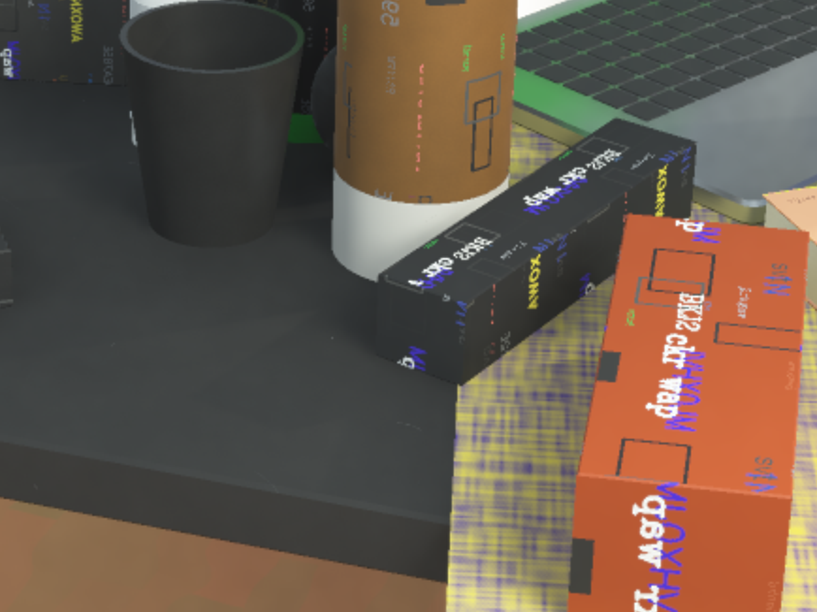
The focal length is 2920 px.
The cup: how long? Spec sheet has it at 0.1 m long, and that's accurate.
0.1 m.
